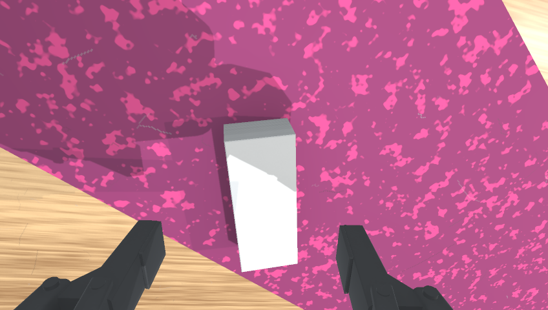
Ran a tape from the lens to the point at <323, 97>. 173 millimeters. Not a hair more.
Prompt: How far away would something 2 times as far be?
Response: 346 millimeters

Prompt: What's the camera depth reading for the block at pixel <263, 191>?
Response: ~168 millimeters

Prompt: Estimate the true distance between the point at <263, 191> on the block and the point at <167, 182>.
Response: ~58 millimeters

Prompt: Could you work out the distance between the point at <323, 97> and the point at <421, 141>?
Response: ~72 millimeters

